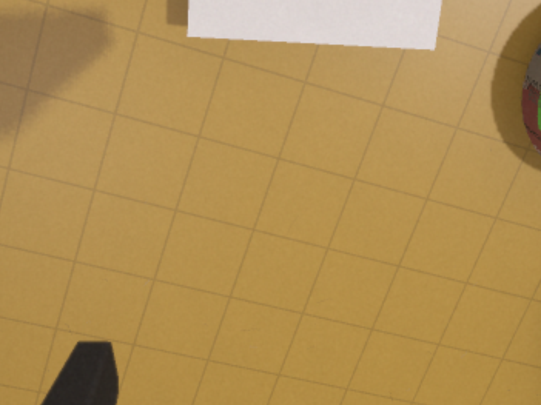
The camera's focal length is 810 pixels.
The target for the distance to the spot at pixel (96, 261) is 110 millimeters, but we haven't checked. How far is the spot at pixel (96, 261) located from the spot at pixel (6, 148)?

61 millimeters

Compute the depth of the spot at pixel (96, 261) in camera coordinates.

356 millimeters

